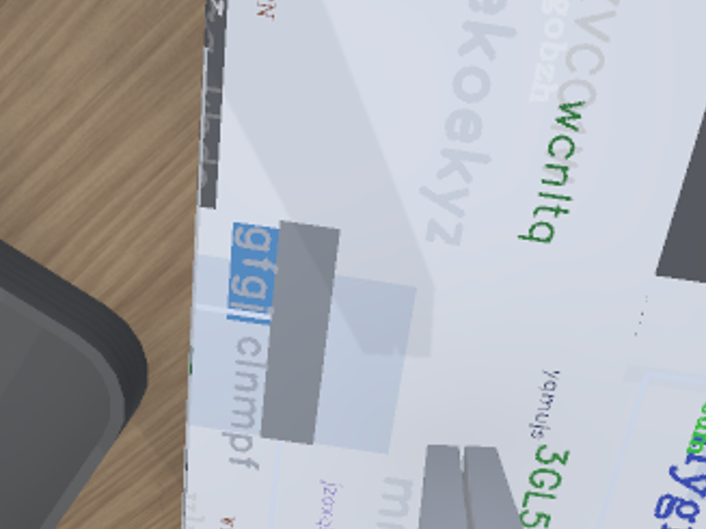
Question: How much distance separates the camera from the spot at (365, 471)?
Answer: ~4.9 inches

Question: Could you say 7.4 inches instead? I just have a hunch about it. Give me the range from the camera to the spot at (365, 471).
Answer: ~4.9 inches

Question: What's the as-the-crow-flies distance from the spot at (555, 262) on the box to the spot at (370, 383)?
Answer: ~1.4 inches

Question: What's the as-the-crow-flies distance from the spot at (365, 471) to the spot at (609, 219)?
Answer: ~2.3 inches

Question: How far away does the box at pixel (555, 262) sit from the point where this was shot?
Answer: ~4.2 inches

